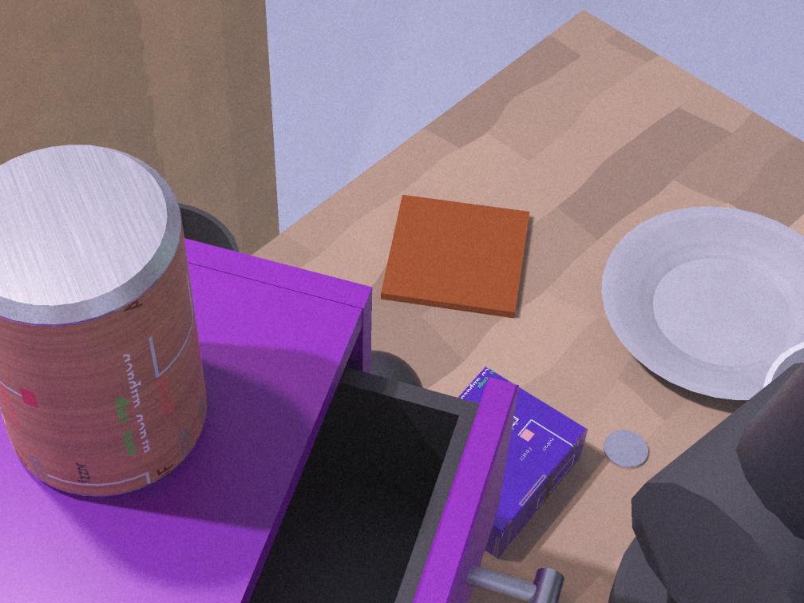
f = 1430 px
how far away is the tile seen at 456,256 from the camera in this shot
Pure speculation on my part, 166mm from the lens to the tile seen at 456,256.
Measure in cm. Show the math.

True size: about 7.9 cm
Edges: (391, 246), (522, 265)
Size in pixels = sqrt((522 - 391)^2 + (265 - 246)^2) = 132 px
Depth = focal length * true size / size in pixels = 1430 * 7.9 / 132 = 85.6 cm
